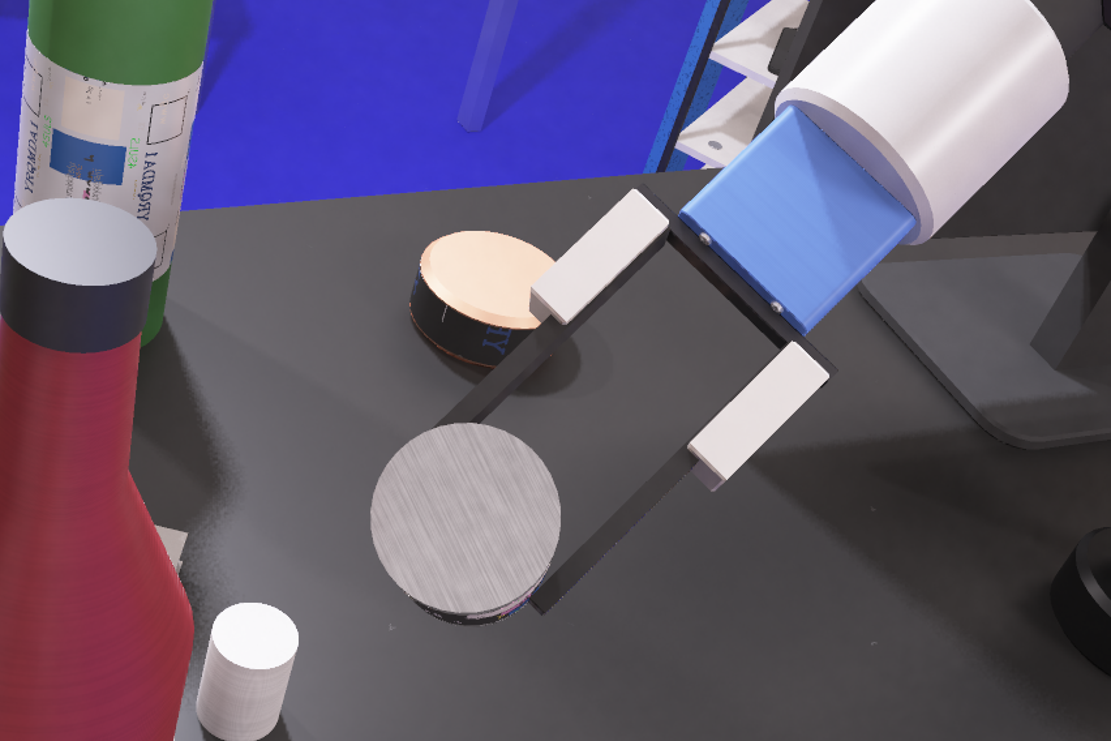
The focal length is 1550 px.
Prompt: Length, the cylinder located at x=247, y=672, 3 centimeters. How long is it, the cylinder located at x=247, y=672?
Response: 3 centimeters.

